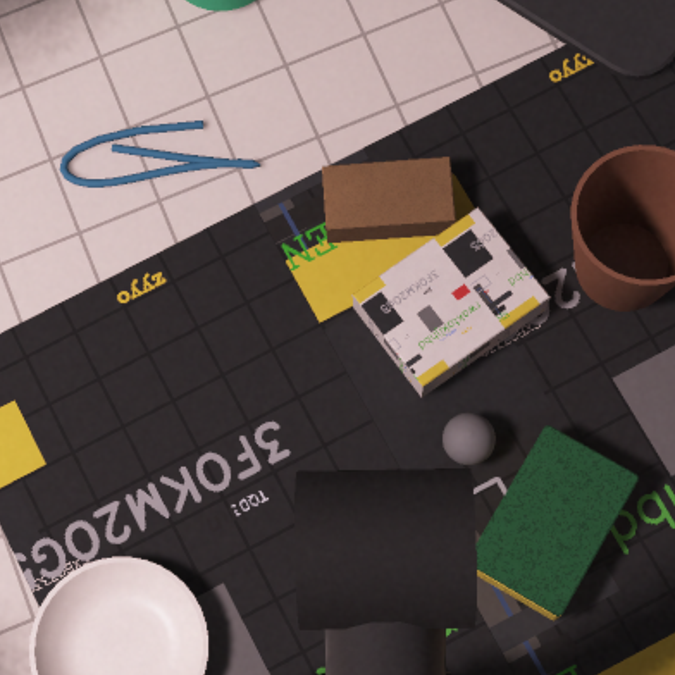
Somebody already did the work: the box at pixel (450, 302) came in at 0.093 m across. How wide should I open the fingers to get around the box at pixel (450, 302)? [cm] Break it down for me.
True size ≈ 9.3 cm (your figure)
No estimate is needed, so the answer is 9.3 cm.
